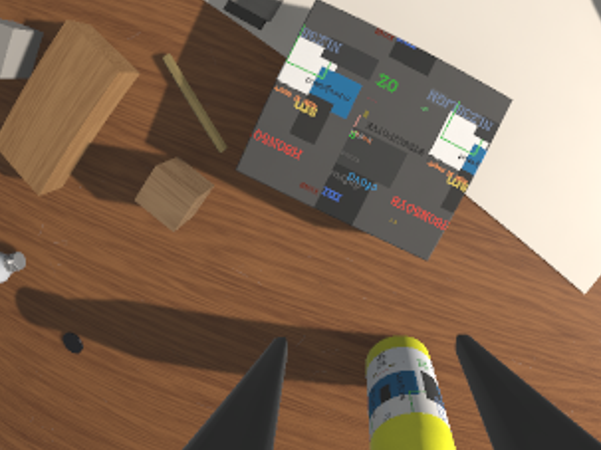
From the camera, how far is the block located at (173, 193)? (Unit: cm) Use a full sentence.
The block located at (173, 193) has a depth from the camera of 25.2 centimetres.
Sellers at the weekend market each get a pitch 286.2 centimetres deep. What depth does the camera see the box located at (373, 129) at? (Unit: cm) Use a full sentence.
The scene depth at the box located at (373, 129) is 23 centimetres.
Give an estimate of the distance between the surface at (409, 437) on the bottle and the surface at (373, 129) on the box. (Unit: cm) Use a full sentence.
In the real scene, the surface at (409, 437) on the bottle and the surface at (373, 129) on the box are separated by 15.9 centimetres, point to point.
